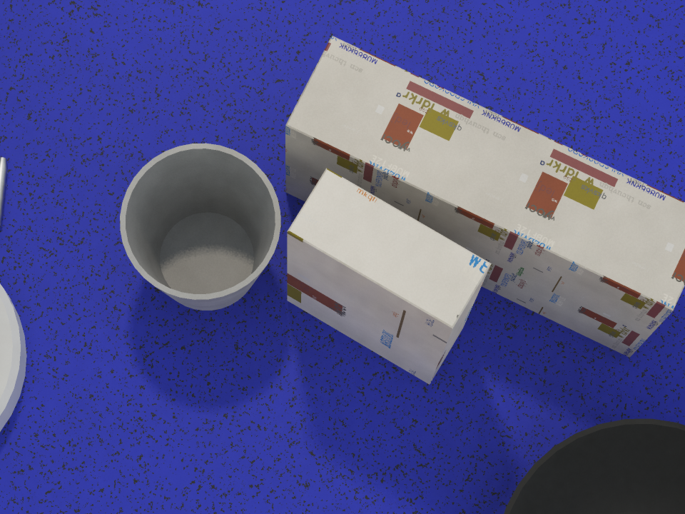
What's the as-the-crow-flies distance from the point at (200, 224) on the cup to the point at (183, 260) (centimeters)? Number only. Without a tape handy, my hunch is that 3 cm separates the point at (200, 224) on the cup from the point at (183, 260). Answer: 2.4
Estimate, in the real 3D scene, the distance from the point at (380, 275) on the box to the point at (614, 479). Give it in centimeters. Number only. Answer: 23.1
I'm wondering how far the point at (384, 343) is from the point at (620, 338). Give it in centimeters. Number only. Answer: 13.4
